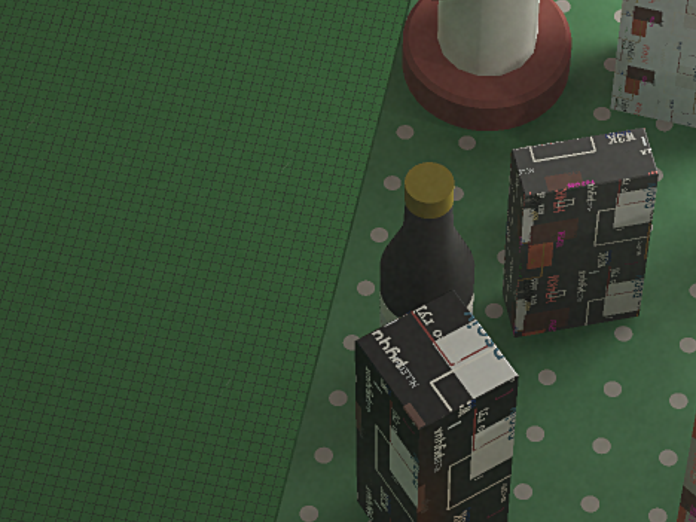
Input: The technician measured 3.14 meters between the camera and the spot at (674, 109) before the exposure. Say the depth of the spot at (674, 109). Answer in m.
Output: 3.14 meters
